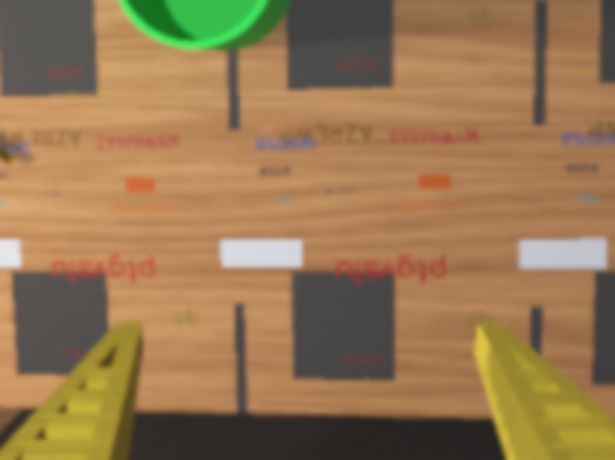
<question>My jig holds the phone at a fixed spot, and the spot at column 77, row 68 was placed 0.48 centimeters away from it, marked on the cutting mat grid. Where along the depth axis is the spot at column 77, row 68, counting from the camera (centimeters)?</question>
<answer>Roughly 54.5 centimeters. The 0.48 centimeters figure must have the wrong number or unit.</answer>
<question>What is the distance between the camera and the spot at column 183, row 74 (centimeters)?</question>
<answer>54.2 centimeters</answer>
